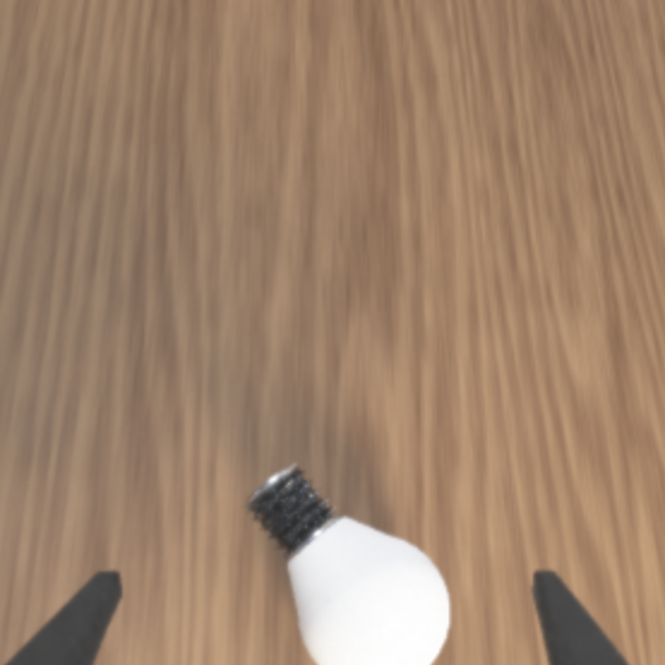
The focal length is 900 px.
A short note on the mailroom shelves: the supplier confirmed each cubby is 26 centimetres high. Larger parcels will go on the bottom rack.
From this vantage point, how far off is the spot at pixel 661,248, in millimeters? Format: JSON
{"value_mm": 252}

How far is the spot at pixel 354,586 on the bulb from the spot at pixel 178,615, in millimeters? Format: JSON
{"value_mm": 37}

